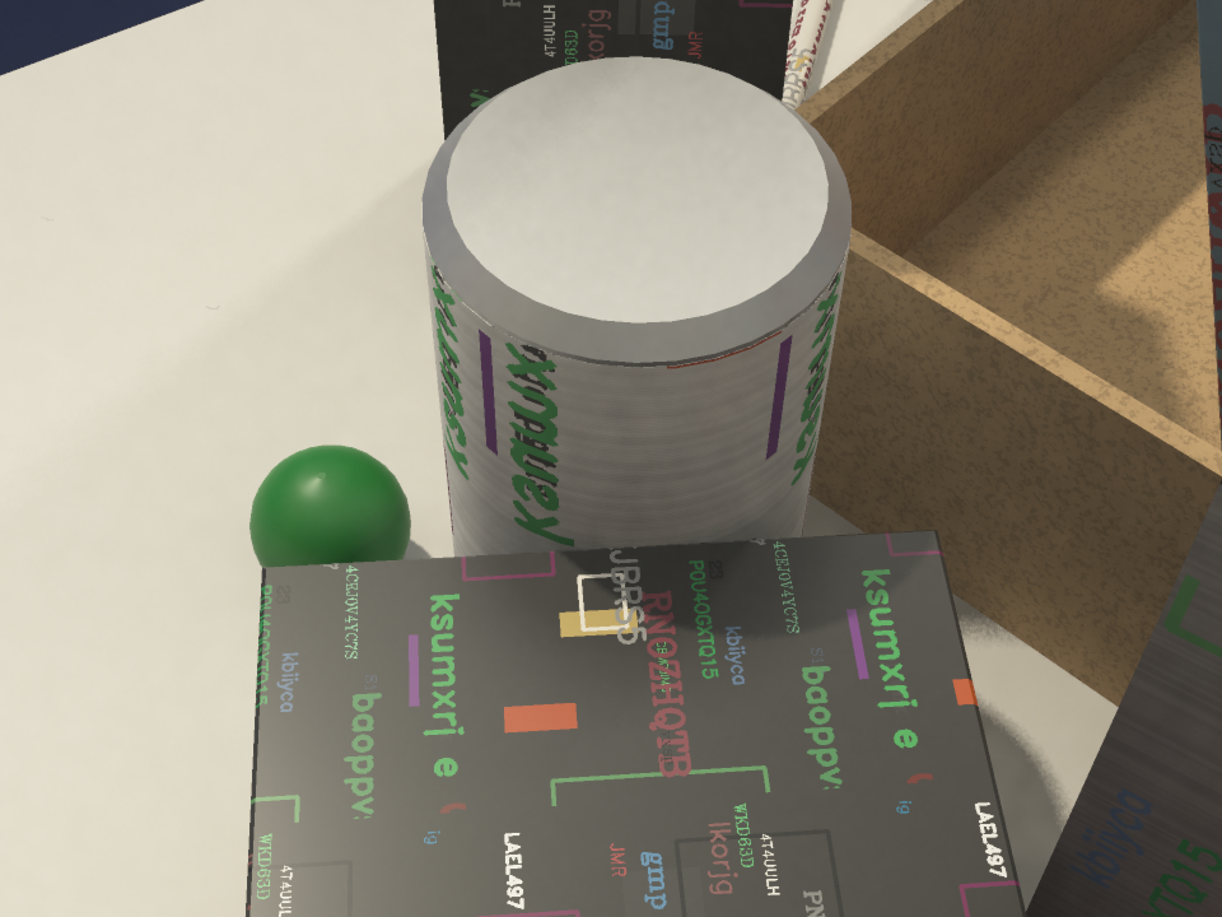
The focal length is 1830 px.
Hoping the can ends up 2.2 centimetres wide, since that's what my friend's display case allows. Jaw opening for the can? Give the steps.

Distance from the camera ~ 27.8 cm
Edges: (431, 313), (841, 289)
Span in pixels = sqrt((841 - 431)**2 + (313 - 289)**2) = 411 px
Physical span = distance from the camera * span in pixels / focal length = 27.8 * 411 / 1830 = 6.2 cm
